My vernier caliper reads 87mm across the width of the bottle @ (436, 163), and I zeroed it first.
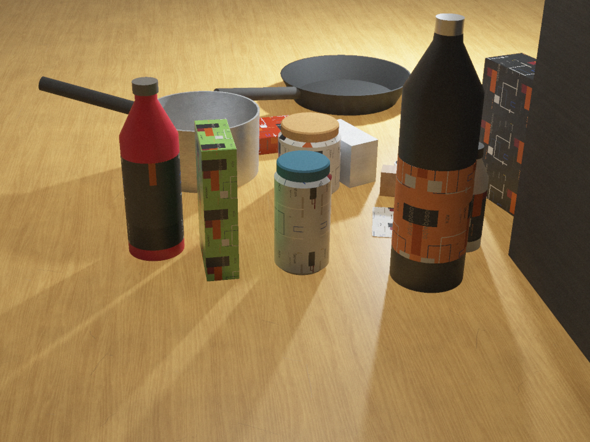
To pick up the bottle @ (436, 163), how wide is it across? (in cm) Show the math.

Actual span ≈ 8.7 cm (given)
Answer: 8.7 cm
